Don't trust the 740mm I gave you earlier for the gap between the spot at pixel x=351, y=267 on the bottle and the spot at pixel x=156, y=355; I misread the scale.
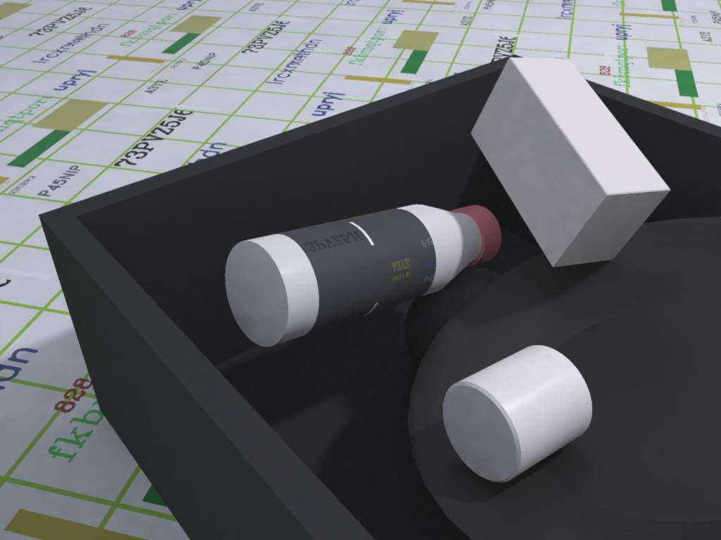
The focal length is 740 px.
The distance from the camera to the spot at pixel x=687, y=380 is 288mm.
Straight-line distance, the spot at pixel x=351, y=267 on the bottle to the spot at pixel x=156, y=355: 89mm.
